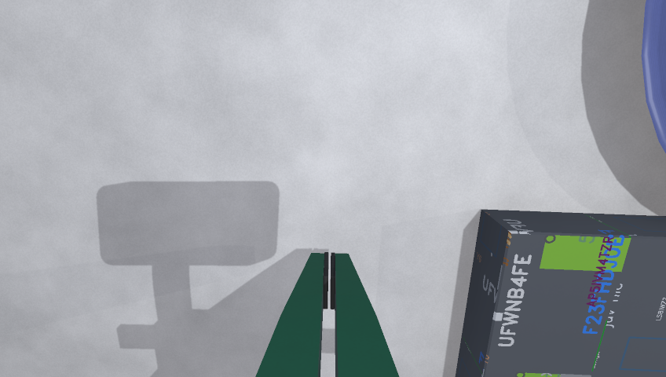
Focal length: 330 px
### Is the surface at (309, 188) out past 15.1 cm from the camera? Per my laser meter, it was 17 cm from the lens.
Yes

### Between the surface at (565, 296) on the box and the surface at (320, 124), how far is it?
13.7 cm

